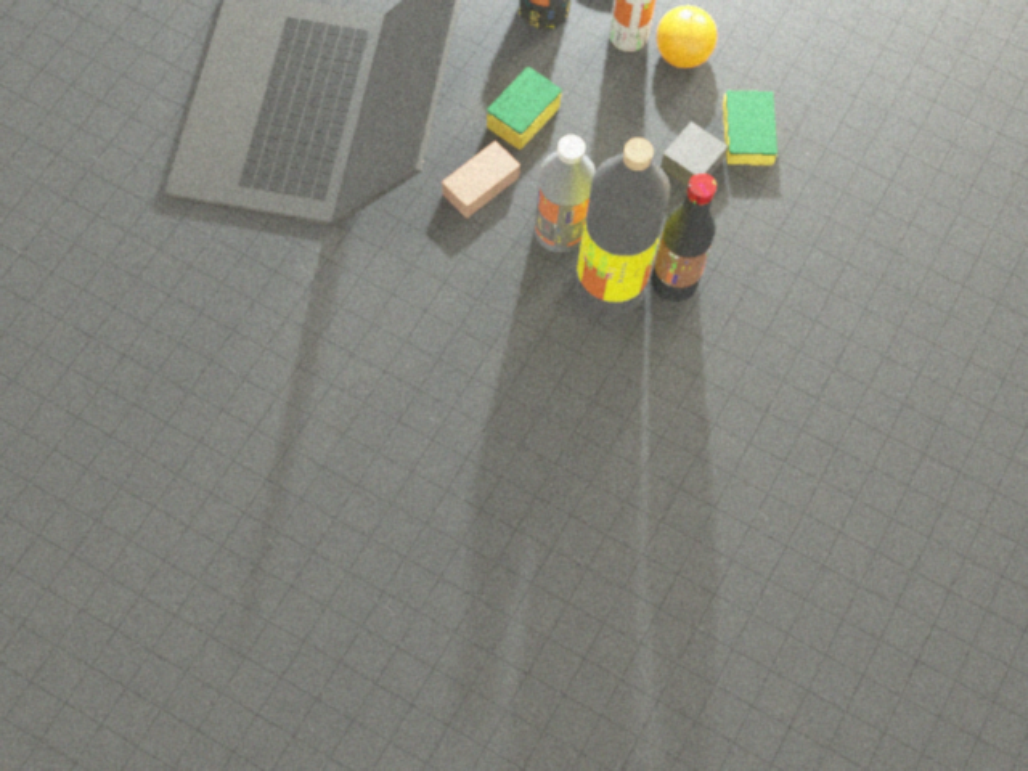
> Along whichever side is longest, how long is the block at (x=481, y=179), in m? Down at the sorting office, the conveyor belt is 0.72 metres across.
0.1 metres
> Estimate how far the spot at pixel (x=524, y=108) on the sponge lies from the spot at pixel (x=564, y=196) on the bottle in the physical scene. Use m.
0.21 metres
